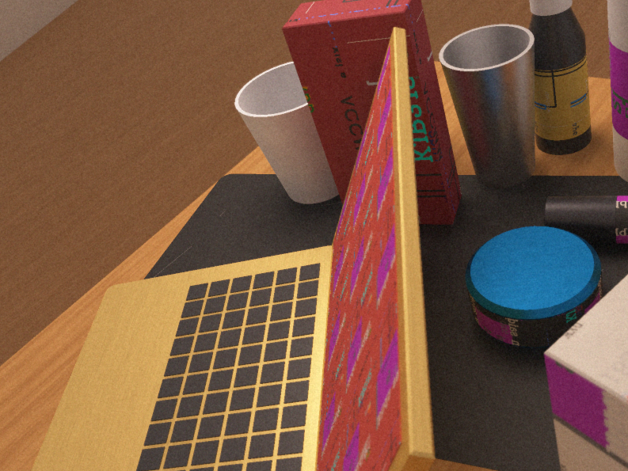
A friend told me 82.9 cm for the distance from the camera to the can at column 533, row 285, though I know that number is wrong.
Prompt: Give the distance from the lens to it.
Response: 44 cm

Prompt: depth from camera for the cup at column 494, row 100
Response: 51.6 cm

